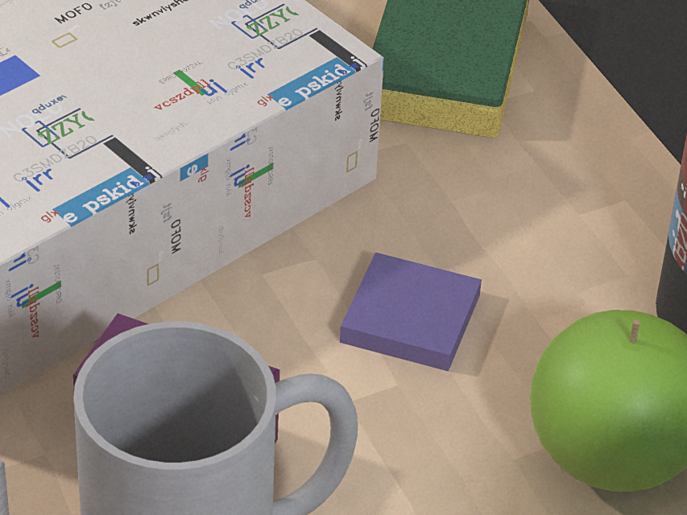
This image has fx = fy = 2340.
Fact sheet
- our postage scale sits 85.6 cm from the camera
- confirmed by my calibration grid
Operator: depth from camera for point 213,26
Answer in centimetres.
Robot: 99.5 cm
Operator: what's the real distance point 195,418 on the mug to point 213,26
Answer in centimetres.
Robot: 21.6 cm
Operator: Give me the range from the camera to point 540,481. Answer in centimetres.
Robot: 91.2 cm
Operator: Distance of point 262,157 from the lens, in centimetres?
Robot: 96.5 cm
